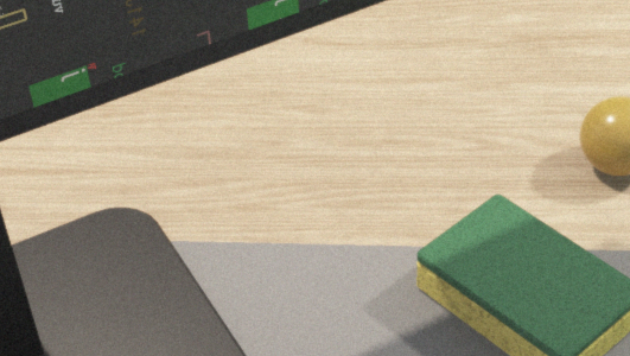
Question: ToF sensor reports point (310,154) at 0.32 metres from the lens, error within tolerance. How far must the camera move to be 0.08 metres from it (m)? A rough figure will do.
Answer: That comes to 0.24 metres.

